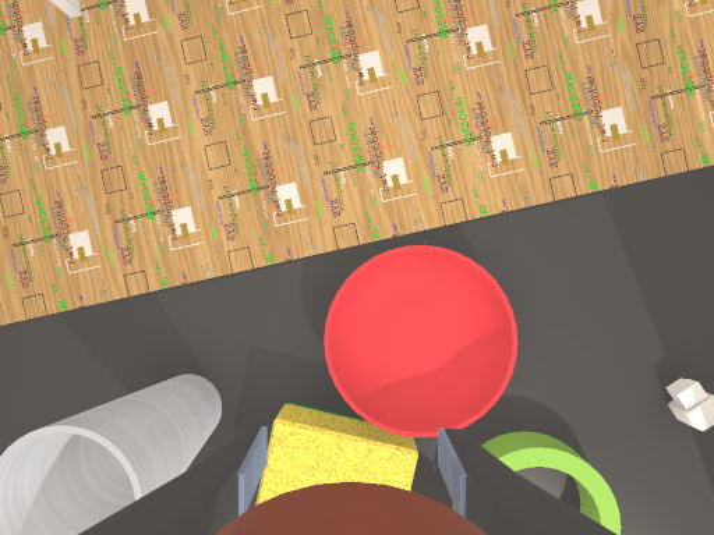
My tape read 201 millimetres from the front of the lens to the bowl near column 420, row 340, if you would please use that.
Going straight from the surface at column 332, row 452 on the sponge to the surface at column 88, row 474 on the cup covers 100 millimetres.
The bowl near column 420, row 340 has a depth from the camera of 201 millimetres.
